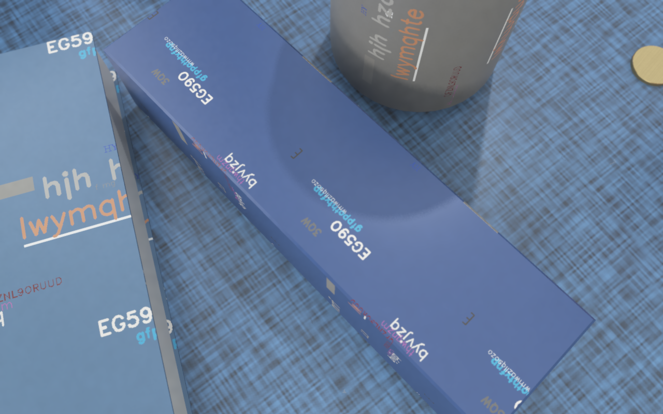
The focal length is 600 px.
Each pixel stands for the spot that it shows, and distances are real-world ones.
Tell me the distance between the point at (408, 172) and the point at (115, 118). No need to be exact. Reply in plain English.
Estimated: 11 cm.
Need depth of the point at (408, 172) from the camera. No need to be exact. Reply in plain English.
The camera is 19 cm from the point at (408, 172).
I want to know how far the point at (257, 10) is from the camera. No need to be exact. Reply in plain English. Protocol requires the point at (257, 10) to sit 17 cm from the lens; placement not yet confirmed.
The point at (257, 10) sits about 25 cm away.
